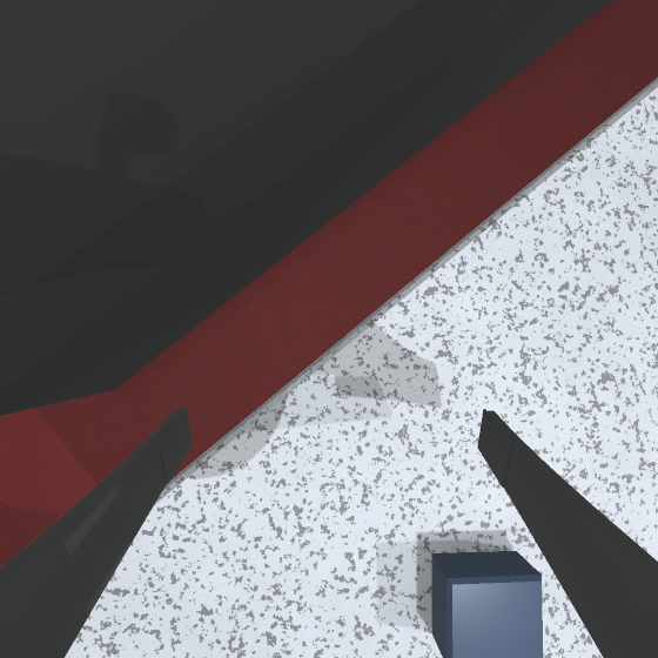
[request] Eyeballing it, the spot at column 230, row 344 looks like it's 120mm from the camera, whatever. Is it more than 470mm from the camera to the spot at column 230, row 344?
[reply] yes
